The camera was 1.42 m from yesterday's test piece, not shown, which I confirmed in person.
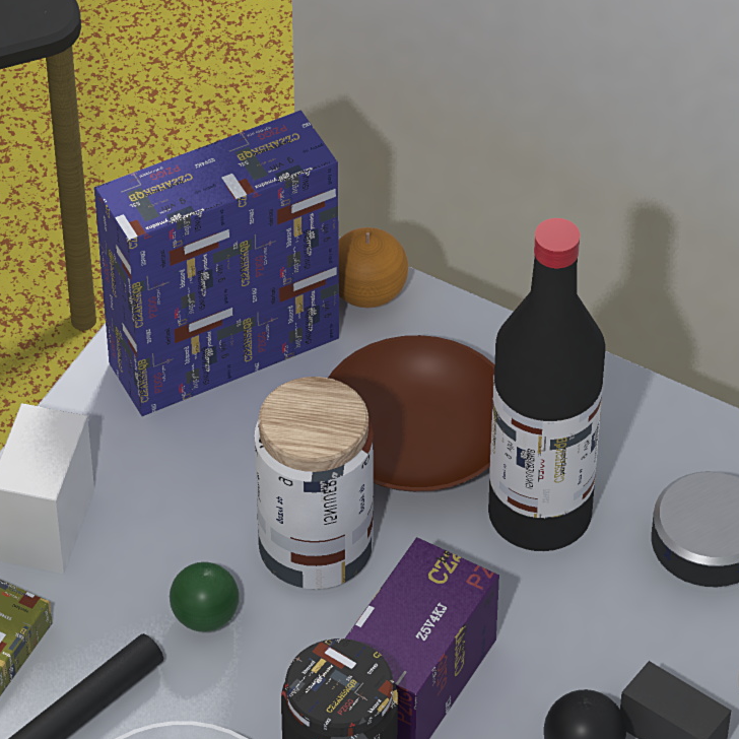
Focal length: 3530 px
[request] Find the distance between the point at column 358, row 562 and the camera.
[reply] 2.53 m
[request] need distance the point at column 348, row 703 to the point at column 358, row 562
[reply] 0.23 m
